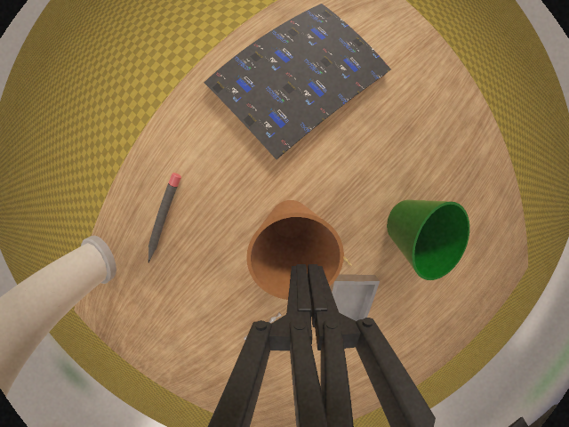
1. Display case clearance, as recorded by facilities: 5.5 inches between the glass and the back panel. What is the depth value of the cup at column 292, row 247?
9.3 inches
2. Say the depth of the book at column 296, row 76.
8 inches
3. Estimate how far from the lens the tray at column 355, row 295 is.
11.2 inches
